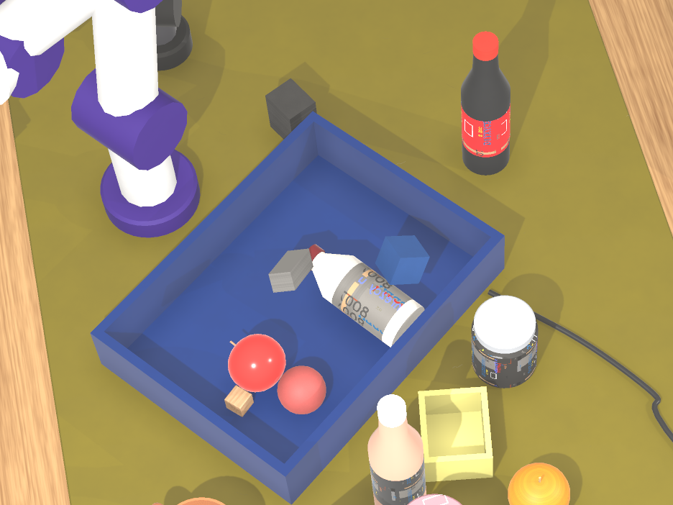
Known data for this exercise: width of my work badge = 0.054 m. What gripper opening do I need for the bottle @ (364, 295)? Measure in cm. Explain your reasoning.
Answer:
Distance ≈ 223.0 cm
Endpoints: (342, 310), (373, 270)
Size in the image = √((373 − 342)² + (310 − 270)²) = 51 px
Focal length ≈ 1890 px
Actual size = distance × size in the image ÷ focal length = 223.0 × 51 ÷ 1890 = 6.0 cm
